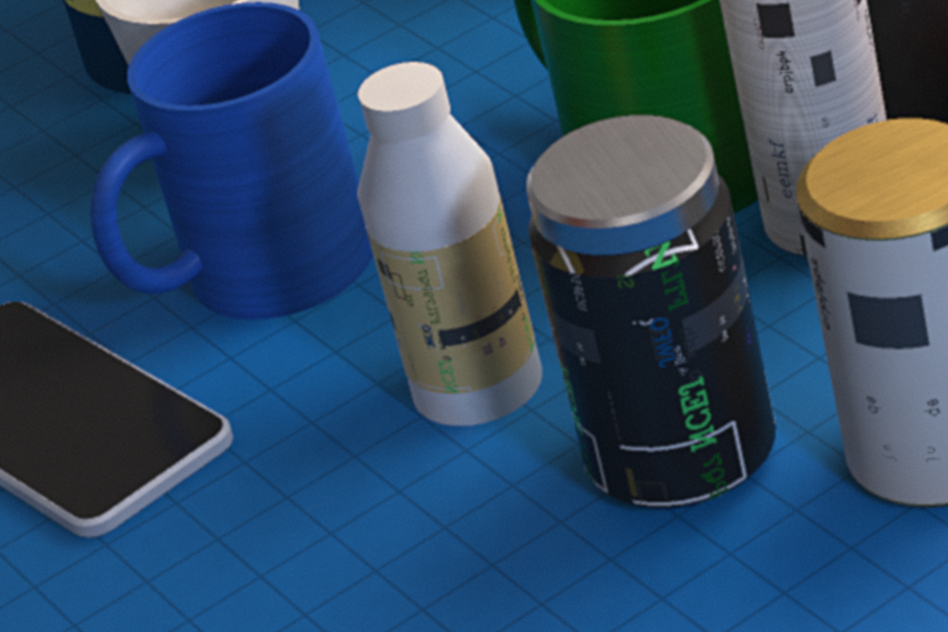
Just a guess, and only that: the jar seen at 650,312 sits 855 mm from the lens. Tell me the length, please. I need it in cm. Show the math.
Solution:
Depth ≈ 117.5 cm
Opposite edges: (605, 119), (698, 503)
Span in pixels = √((698 - 605)² + (503 - 119)²) = 395 px
Focal length ≈ 3420 px
Actual span = depth × span in pixels / focal length = 117.5 × 395 / 3420 = 13.6 cm
